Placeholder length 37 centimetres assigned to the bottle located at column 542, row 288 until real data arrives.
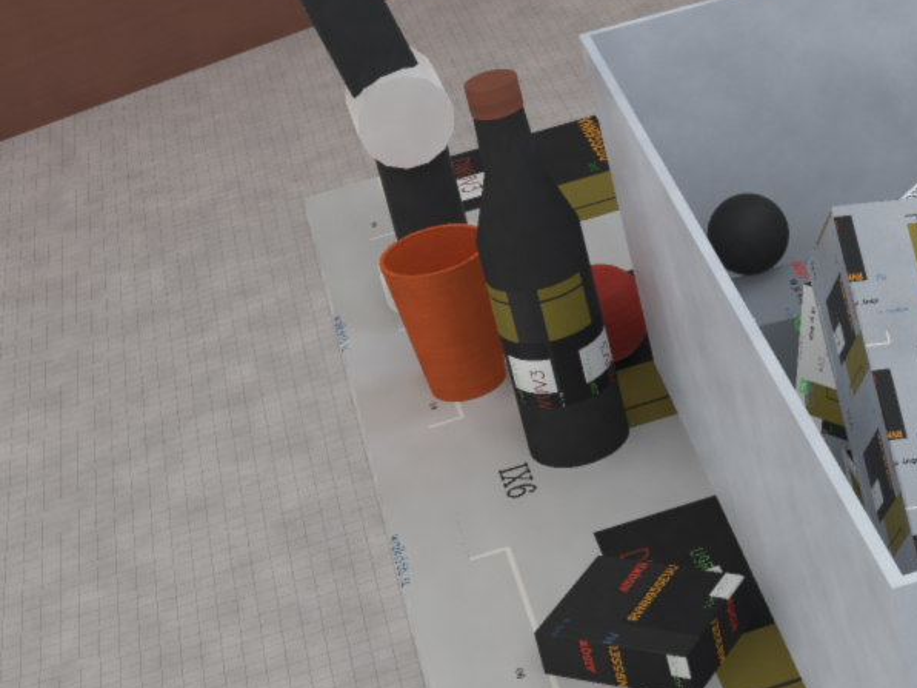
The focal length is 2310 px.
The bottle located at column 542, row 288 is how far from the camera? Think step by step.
Physical size ~ 23.6 cm
Endpoints: (487, 71), (585, 464)
Apparent size = sqrt((585 - 487)**2 + (464 - 71)**2) = 405 px
Depth = focal length * physical size / apparent size = 2310 * 23.6 / 405 = 134.6 cm
